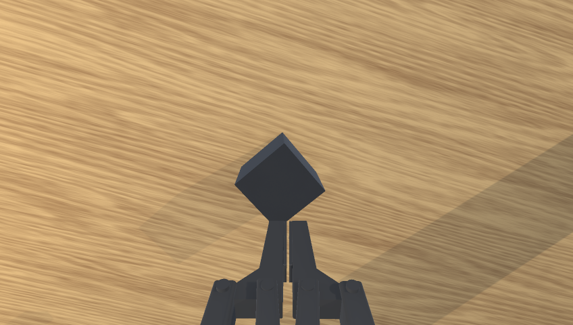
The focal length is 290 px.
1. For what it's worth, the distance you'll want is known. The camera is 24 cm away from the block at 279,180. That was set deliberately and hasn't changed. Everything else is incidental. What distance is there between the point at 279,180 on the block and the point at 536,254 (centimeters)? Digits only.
31.9
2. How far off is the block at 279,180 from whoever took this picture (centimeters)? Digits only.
24
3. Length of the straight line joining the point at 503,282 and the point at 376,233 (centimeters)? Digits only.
17
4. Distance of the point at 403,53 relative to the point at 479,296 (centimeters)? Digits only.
29.5
